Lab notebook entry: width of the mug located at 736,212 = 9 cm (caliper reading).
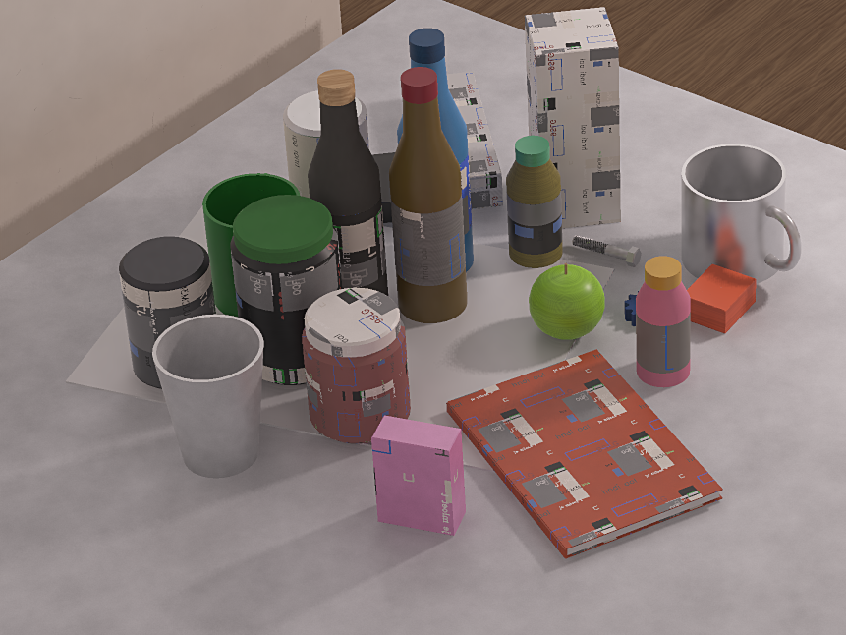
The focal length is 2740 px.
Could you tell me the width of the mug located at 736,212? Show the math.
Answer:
Real span = 9.0 cm (from the question)
No estimate is needed, so the answer is 9.0 cm.
